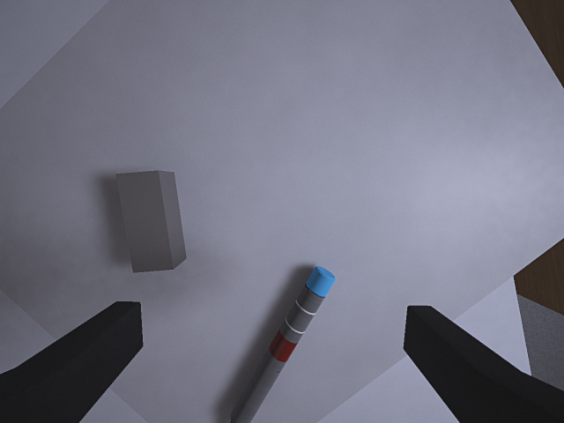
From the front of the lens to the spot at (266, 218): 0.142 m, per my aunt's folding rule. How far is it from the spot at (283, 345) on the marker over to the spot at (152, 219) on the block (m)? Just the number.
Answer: 0.11
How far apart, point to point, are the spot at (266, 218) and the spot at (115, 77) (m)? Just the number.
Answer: 0.123
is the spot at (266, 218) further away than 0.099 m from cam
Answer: yes
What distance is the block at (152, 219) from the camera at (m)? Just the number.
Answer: 0.122
